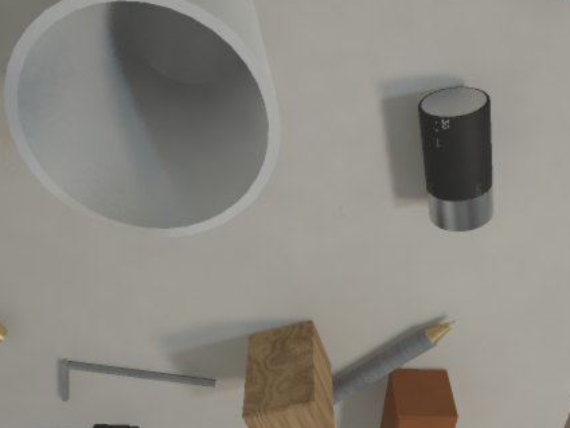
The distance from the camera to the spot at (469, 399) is 34.3 centimetres.
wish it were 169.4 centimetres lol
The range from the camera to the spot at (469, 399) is 34.3 centimetres.
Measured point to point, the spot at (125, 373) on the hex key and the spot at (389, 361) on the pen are 13.5 centimetres apart.
